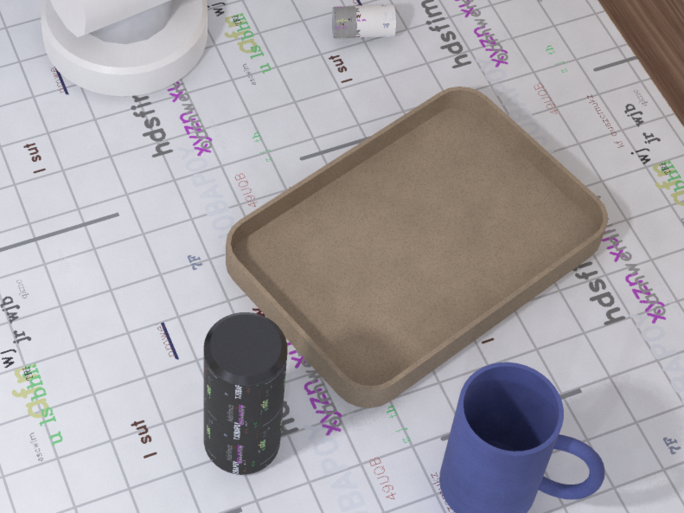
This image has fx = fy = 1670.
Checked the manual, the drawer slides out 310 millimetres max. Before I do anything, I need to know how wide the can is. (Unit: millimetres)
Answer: 52
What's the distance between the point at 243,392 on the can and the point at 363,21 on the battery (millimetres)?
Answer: 419
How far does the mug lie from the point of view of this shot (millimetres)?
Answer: 1133
